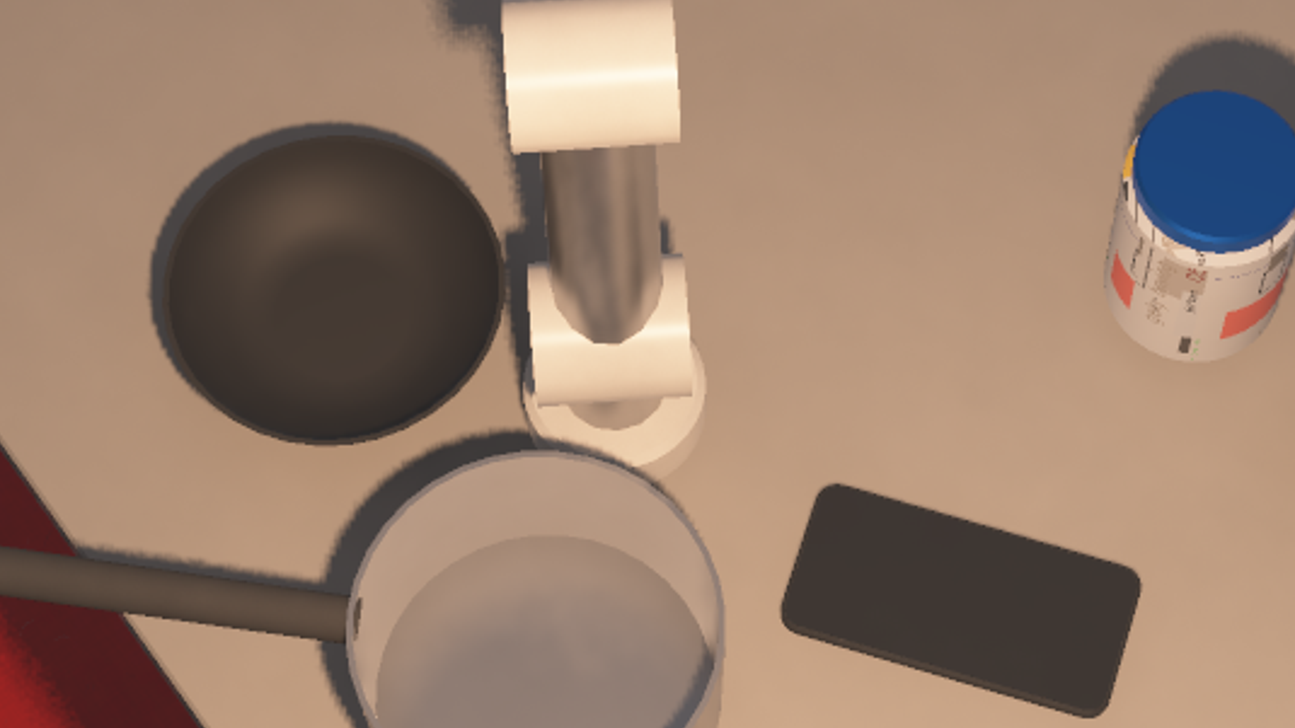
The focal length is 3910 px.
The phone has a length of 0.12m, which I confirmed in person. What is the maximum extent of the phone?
0.12m.
